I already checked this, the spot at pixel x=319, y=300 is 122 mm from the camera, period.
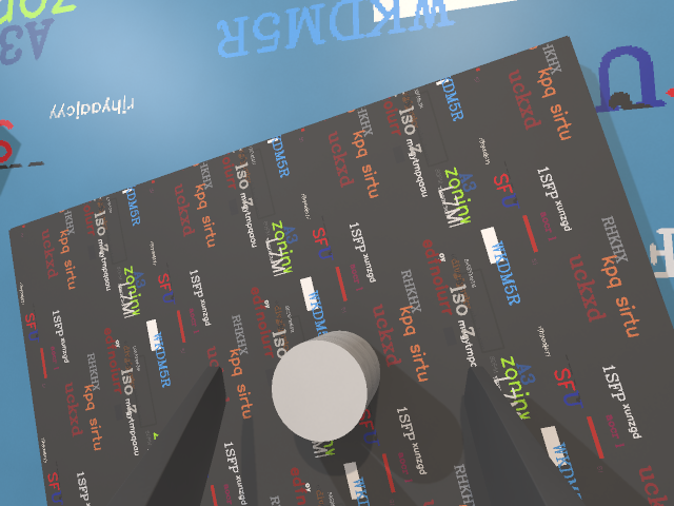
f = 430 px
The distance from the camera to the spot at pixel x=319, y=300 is 122 mm.
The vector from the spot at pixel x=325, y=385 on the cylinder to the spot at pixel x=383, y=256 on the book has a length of 40 mm.
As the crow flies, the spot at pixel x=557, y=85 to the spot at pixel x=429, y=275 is 60 mm.
